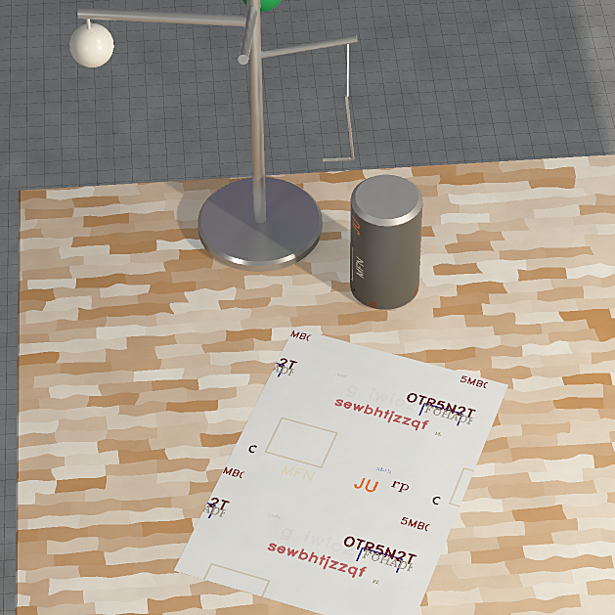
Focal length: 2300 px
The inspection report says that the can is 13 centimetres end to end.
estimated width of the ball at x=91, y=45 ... 4 centimetres
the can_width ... 6 centimetres
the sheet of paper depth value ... 202 centimetres
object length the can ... 13 centimetres
